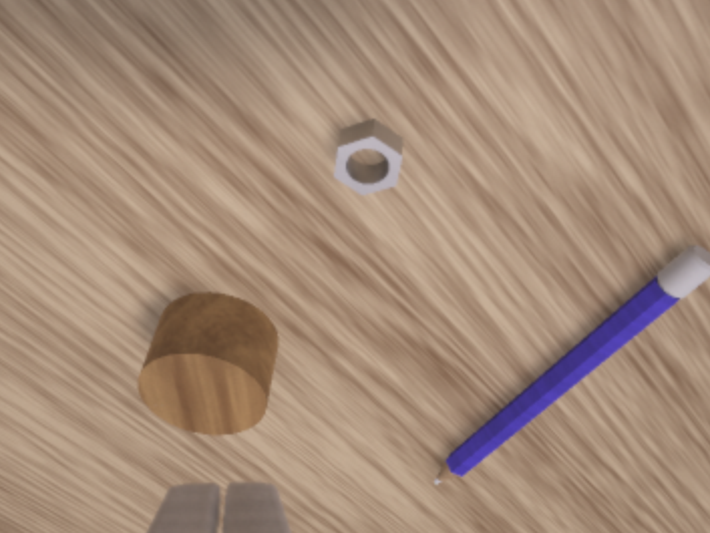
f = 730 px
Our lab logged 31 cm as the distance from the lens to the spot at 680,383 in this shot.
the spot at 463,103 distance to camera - 23 cm.
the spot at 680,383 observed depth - 31 cm.
